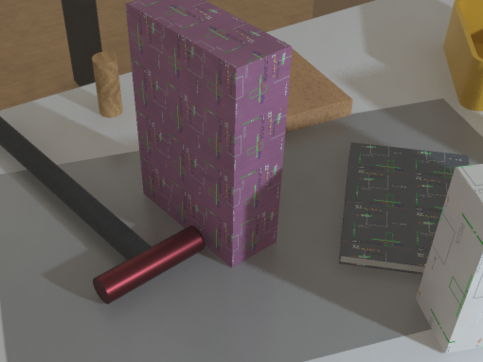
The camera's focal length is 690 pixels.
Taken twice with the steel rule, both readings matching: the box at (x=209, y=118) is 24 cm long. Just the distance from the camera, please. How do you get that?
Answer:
True size = 24.0 cm (given)
Endpoints: (206, 1), (231, 266)
Size in pixels = sqrt((231 - 206)**2 + (266 - 1)**2) = 266 px
Distance = focal length * true size / size in pixels = 690 * 24.0 / 266 = 62.3 cm
